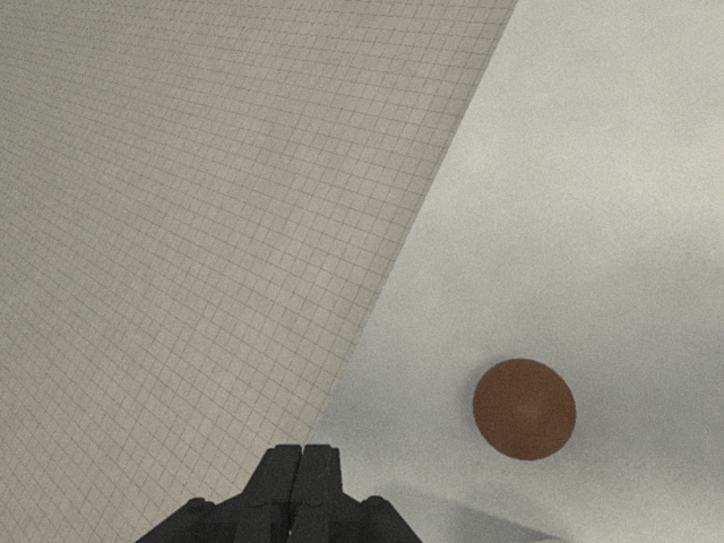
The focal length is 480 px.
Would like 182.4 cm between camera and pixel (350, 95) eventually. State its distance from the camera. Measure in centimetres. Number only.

141.5

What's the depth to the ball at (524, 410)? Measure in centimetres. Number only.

29.6

